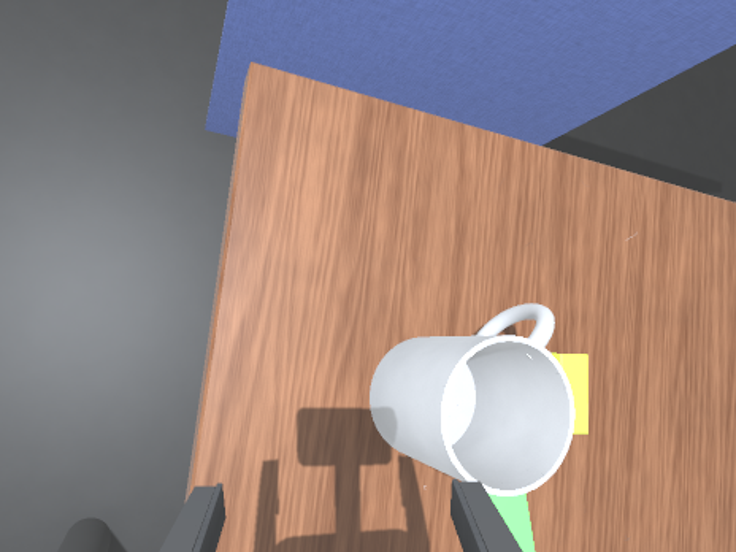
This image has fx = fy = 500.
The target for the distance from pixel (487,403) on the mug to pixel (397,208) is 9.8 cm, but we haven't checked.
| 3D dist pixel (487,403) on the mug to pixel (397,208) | 14.5 cm |
